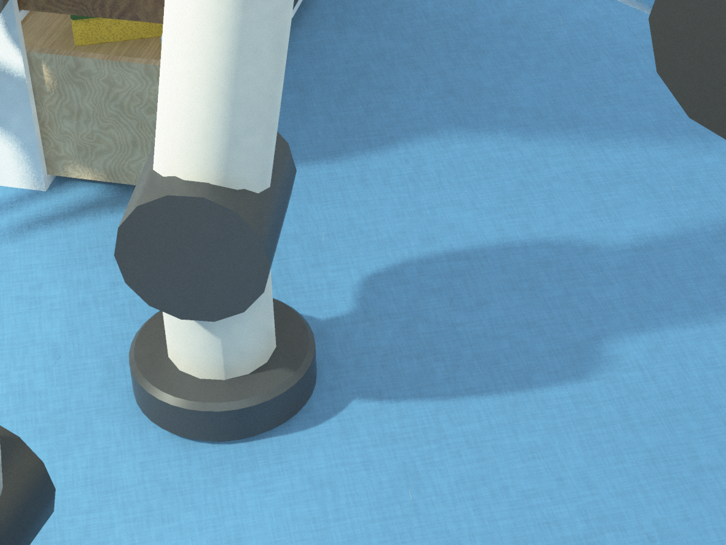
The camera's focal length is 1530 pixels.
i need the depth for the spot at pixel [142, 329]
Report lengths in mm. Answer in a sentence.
The range from the camera to the spot at pixel [142, 329] is 1078mm.
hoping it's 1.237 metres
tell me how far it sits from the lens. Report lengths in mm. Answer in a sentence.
The distance between the lens and the spot at pixel [142, 329] is 1078mm.
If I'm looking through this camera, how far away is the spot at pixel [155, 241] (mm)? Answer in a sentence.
The distance from the camera to the spot at pixel [155, 241] is 948mm.
